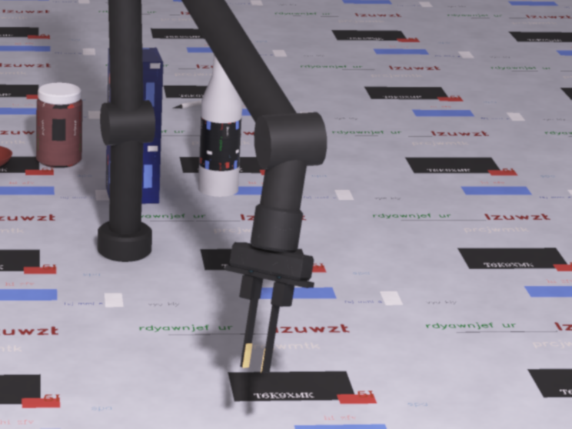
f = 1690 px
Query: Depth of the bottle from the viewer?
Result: ~2.46 m
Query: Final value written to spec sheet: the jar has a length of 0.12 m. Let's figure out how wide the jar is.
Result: ~0.06 m
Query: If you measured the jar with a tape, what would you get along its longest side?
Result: 0.12 m
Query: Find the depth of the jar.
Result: ~2.39 m
